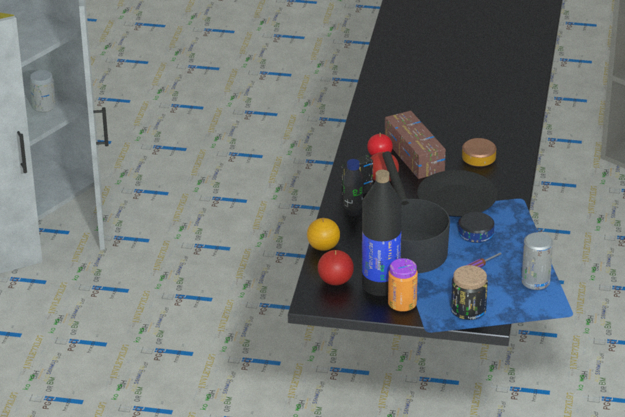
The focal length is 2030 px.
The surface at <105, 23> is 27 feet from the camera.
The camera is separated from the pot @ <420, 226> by 18 feet.
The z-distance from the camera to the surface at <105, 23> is 27 feet.
